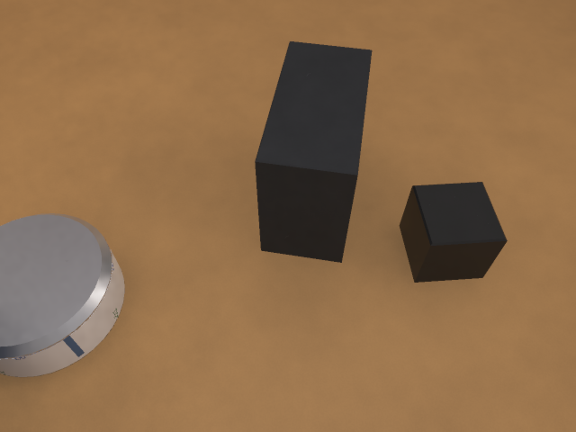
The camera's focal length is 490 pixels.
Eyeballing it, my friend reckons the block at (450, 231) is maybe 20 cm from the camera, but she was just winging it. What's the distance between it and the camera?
26 cm
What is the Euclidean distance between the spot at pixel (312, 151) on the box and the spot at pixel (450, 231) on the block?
8.7 cm
